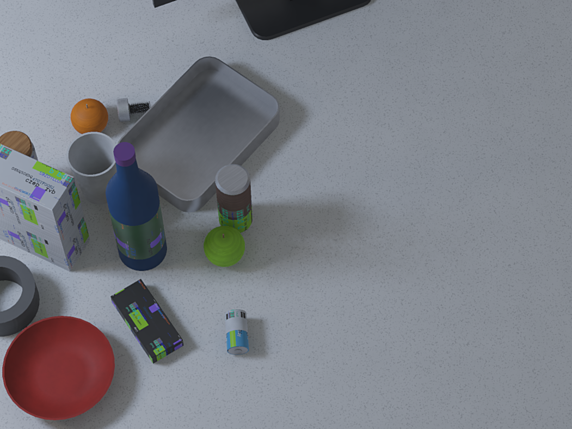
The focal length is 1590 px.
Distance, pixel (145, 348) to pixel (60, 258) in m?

0.2 metres or so.

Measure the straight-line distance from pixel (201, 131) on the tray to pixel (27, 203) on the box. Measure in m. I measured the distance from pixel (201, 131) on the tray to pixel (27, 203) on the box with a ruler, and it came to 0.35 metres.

It comes to 0.35 metres.

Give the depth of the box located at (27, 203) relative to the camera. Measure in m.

That's 2.15 metres.

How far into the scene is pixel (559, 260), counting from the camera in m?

Depth: 2.29 metres.

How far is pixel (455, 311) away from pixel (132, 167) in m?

Straight line: 0.51 metres.

